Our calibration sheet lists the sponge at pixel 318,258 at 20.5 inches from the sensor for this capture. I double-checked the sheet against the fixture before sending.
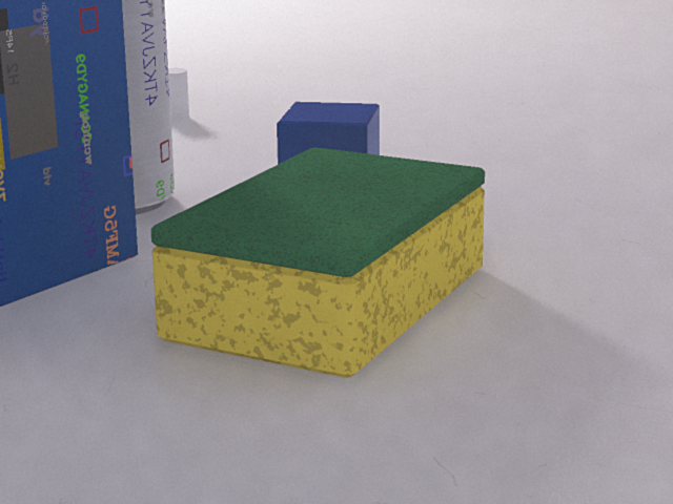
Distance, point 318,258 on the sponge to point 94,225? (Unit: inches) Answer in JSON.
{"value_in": 6.7}
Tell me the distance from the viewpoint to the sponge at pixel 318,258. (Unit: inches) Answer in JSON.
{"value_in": 20.5}
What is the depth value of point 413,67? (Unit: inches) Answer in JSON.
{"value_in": 44.8}
